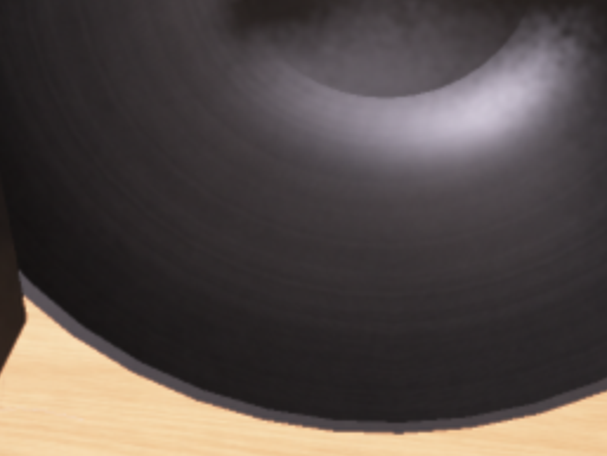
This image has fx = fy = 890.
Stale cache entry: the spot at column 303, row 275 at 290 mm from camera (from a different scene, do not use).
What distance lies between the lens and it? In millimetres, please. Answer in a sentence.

The distance from the camera to the spot at column 303, row 275 is 179 mm.

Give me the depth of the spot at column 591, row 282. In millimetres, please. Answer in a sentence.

The depth of the spot at column 591, row 282 is 166 mm.

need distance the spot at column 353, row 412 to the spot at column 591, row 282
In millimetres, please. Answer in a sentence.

The Euclidean distance from the spot at column 353, row 412 to the spot at column 591, row 282 measures 50 mm.

